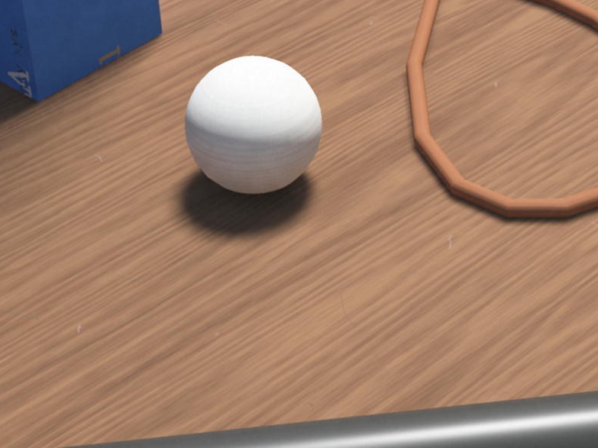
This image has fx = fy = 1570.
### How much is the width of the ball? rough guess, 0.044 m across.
roughly 0.039 m

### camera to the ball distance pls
roughly 0.436 m

